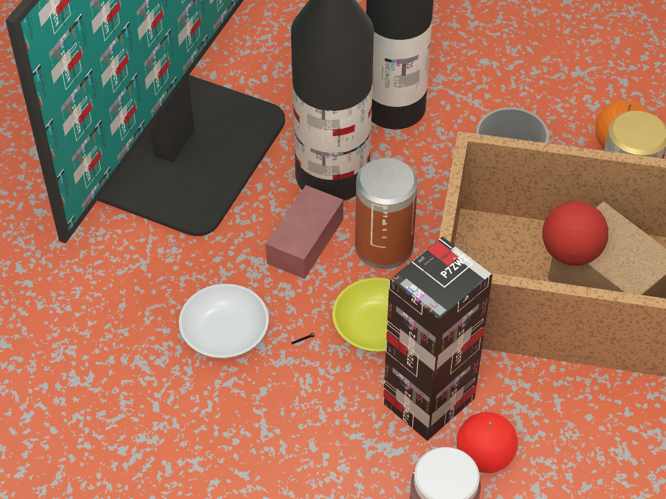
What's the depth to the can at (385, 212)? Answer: 5.1 feet
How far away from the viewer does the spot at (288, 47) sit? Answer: 6.1 feet
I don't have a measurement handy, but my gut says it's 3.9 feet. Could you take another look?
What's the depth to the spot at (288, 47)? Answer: 6.1 feet
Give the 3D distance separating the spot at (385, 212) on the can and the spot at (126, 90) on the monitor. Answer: 1 foot
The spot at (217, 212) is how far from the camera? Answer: 5.5 feet
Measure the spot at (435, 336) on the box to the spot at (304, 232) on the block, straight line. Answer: 1 foot
